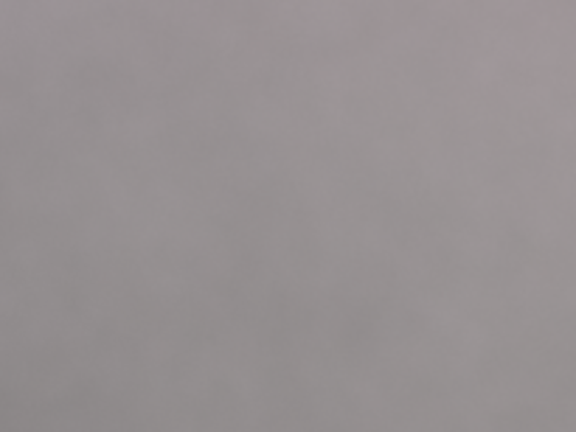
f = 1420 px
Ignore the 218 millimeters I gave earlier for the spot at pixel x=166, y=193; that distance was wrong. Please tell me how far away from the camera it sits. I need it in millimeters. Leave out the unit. 306
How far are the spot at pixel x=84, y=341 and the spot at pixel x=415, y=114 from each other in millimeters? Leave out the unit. 98
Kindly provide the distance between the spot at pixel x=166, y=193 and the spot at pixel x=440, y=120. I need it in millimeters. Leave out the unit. 63
